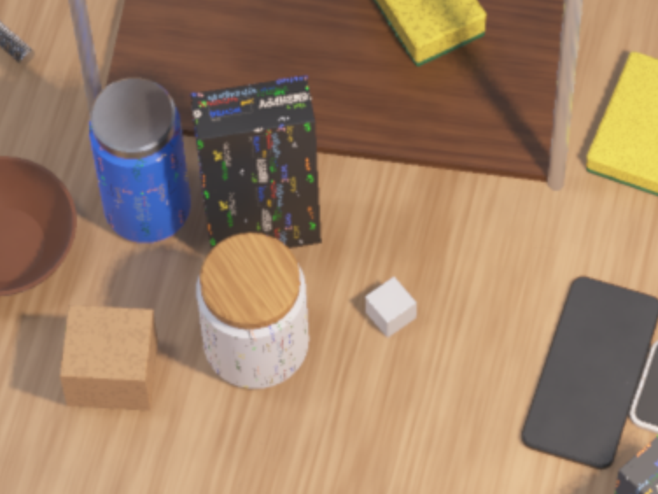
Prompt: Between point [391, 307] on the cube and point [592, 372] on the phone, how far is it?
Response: 0.16 metres

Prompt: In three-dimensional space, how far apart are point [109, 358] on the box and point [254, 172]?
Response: 0.17 metres

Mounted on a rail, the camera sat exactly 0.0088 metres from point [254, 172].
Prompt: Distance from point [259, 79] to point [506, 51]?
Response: 0.19 metres

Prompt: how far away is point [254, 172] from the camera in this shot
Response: 0.0088 metres can't be right. It looks like about 2.2 metres.

